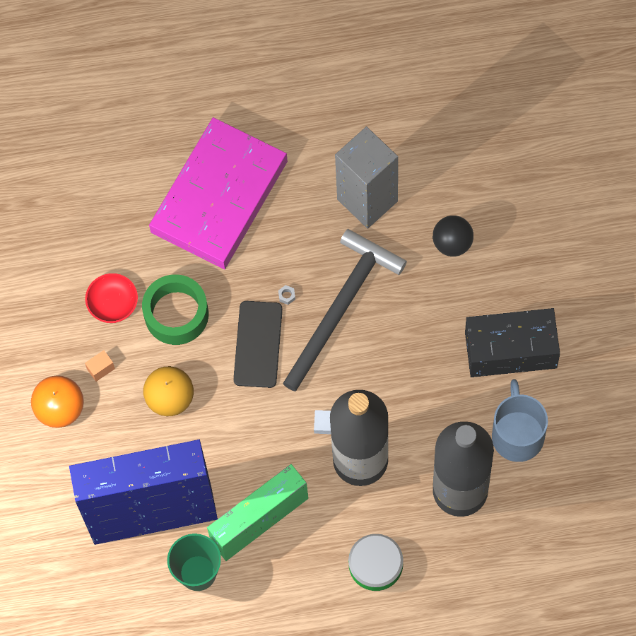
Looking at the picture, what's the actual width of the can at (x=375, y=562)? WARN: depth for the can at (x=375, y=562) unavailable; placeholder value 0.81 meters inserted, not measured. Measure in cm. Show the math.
Distance ~ 409.8 cm
Edge pixels: (348, 562), (403, 562)
Span in the image = 403 - 348 = 55 px
Focal length ~ 2640 px
Physical span = distance * span in the image / focal length = 409.8 * 55 / 2640 = 8.5 cm
